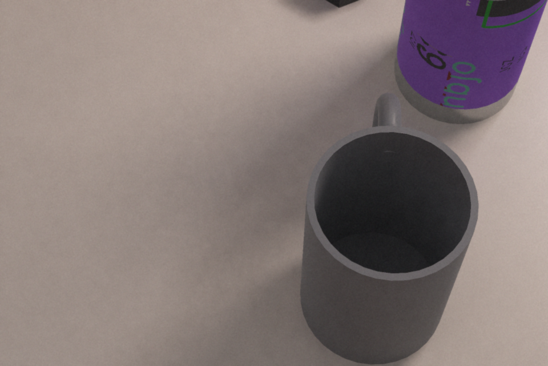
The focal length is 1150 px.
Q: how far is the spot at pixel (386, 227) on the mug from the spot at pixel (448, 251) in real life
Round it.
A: 5 cm
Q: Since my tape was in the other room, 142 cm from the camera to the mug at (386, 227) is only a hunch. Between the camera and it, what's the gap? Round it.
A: 55 cm
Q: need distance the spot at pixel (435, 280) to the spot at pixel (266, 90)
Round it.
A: 18 cm
